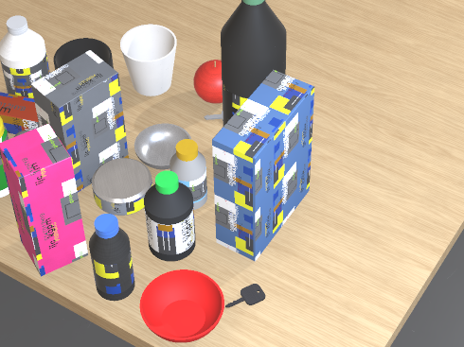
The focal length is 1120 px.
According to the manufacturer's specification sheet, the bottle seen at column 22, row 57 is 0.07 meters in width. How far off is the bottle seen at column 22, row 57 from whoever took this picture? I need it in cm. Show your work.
Real size = 7.0 cm (given)
Edges: (1, 61), (46, 52)
Apparent size = √((46 - 1)² + (61 - 52)²) = 46 px
Depth = focal length × real size / apparent size = 1120 × 7.0 / 46 = 170.4 cm
